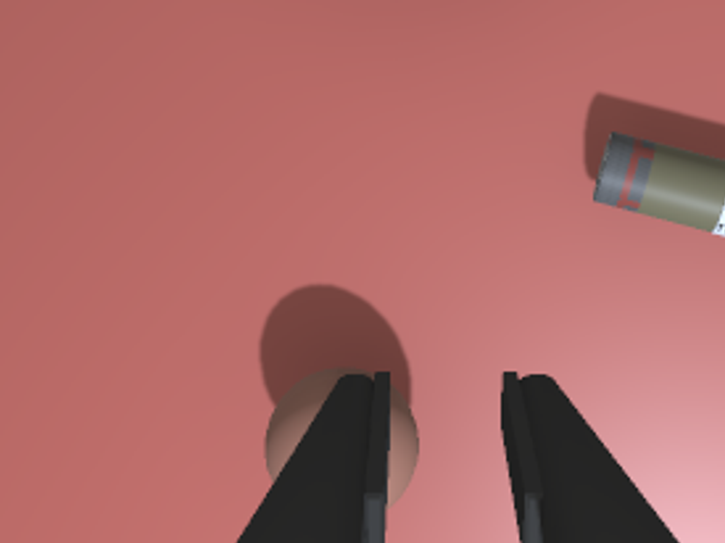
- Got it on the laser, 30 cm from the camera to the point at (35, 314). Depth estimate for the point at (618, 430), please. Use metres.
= 0.272
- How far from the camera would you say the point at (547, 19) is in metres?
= 0.256
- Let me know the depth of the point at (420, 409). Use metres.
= 0.282
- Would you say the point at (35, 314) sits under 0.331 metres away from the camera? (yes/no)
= Yes.
